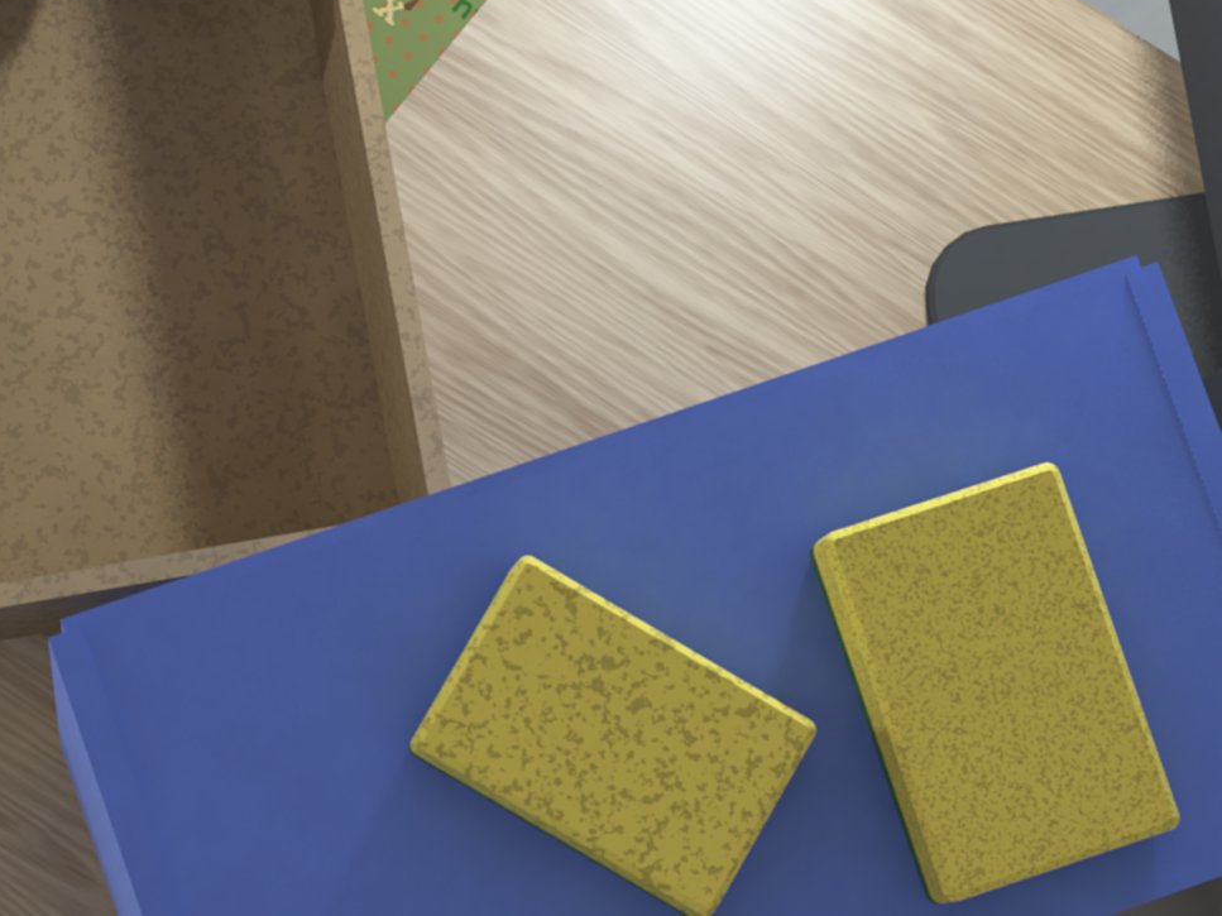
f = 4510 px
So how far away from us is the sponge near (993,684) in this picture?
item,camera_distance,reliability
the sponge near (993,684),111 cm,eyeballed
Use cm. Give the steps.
True size ≈ 6.6 cm
Edge pixels: (869, 726), (1117, 641)
Size in the image = √((1117 - 869)² + (726 - 641)²) = 262 px
Distance from the camera = focal length × true size / size in the image = 4510 × 6.6 / 262 = 113.6 cm
